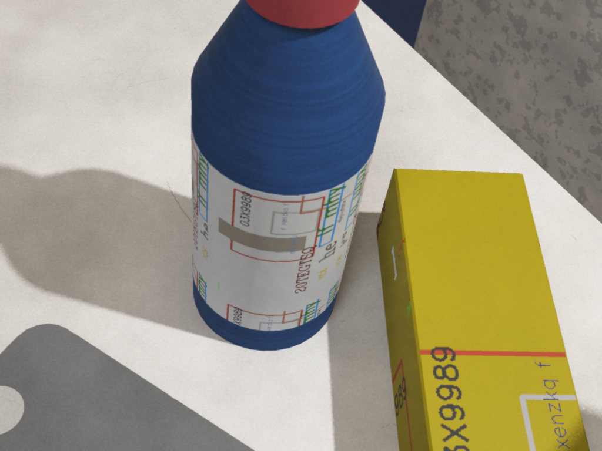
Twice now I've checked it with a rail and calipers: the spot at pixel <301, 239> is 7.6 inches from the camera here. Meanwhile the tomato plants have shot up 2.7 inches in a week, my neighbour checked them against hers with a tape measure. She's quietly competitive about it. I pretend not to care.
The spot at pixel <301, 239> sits 7.6 inches from the camera.
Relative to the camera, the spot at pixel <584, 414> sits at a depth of 9.2 inches.
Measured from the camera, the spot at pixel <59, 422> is 8.5 inches away.
